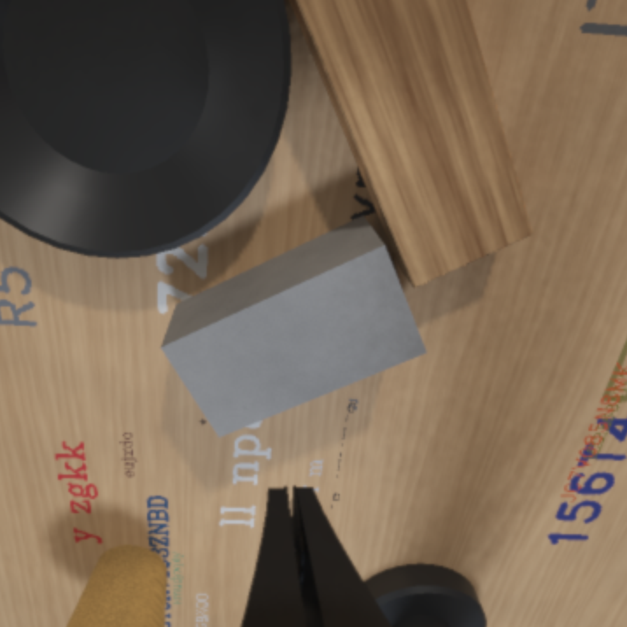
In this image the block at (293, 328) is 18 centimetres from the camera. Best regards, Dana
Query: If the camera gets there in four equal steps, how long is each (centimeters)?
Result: 4.5 centimetres.
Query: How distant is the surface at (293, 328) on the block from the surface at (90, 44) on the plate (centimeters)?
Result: Roughly 11.3 centimetres.
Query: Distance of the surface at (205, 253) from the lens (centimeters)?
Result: Roughly 20.6 centimetres.
